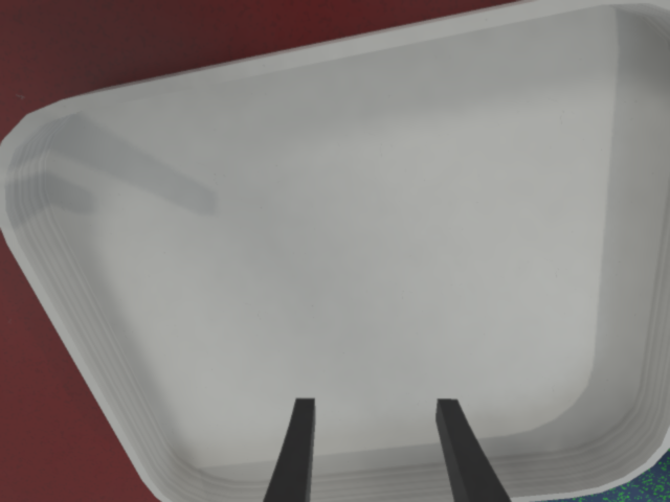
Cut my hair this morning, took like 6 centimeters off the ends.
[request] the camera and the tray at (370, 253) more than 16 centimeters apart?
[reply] Yes
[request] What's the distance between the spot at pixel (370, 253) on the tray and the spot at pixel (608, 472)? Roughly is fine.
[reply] 16 centimeters
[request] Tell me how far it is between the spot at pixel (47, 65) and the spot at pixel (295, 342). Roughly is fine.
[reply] 15 centimeters
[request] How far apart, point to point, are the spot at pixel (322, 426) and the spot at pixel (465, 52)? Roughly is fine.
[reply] 19 centimeters
